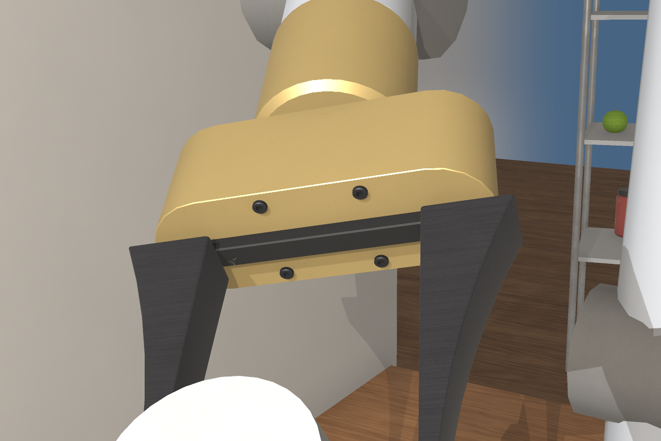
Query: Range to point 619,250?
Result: approximately 2466 mm
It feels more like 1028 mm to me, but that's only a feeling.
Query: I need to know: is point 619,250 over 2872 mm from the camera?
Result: nope
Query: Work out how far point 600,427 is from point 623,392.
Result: approximately 305 mm
